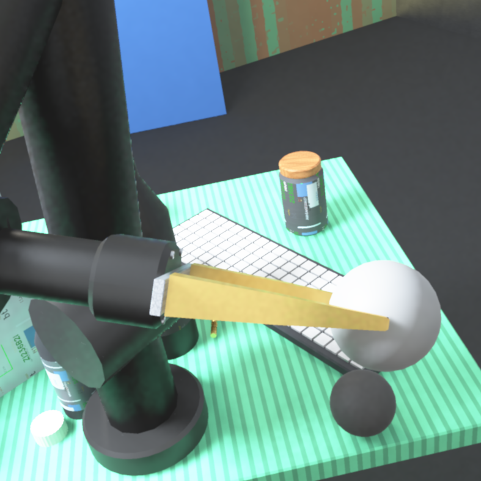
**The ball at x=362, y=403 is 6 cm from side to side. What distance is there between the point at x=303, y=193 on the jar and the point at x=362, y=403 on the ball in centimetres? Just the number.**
35.3

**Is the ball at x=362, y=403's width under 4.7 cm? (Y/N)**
N

